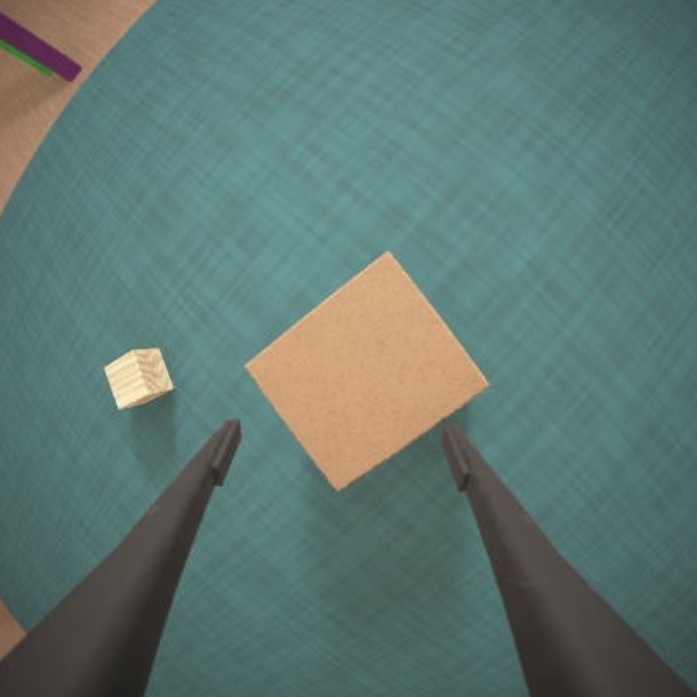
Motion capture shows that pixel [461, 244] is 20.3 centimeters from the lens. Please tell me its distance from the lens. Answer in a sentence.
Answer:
It's 20.3 centimeters away.
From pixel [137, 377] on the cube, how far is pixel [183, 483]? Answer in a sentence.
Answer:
I get 14.2 centimeters.
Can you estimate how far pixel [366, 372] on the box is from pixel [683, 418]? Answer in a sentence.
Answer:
It comes to 20.1 centimeters.
